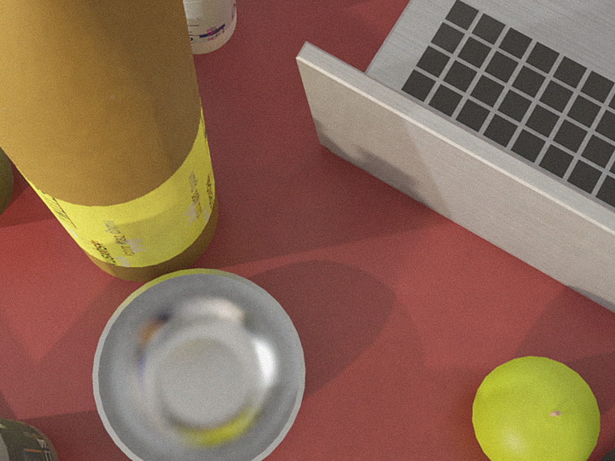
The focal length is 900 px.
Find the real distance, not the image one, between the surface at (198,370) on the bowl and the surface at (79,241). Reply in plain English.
10.5 cm or so.
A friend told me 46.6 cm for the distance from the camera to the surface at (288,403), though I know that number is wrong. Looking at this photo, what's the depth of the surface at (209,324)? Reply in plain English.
Estimated at 52.3 cm.
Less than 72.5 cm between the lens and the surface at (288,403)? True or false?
True.
